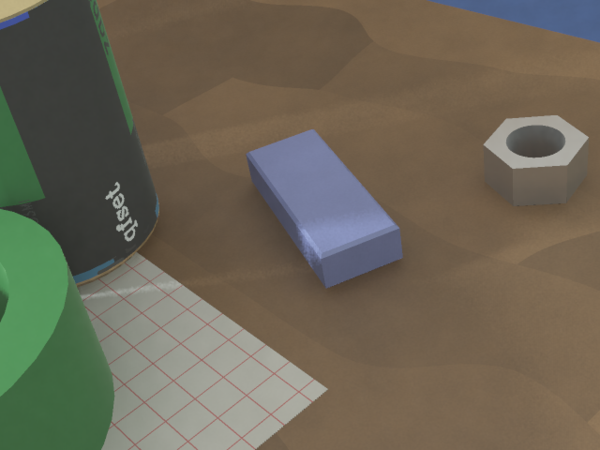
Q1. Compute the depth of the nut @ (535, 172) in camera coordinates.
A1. Approx. 12.8 in

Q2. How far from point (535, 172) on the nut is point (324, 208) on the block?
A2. Approx. 2.9 in

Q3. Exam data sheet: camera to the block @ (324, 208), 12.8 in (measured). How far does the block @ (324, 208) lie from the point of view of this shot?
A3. 12.8 in

